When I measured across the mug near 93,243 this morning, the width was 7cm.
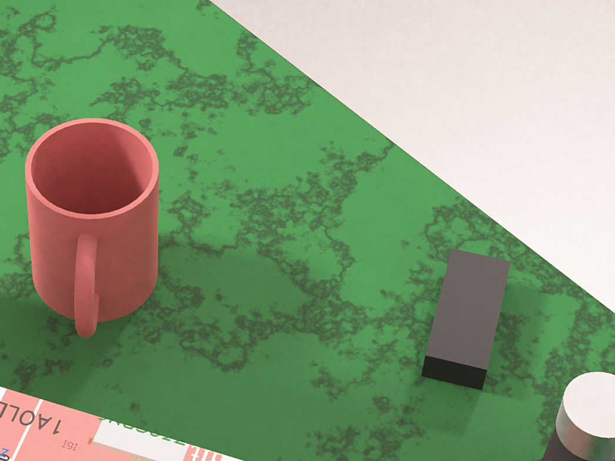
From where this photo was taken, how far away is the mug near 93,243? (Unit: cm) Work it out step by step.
Physical span = 7.0 cm, as given
Edges: (29, 228), (157, 228)
Apparent span = 157 - 29 = 128 px
Focal length ≈ 1890 px
Distance = focal length * physical span / apparent span = 1890 * 7.0 / 128 = 103.4 cm
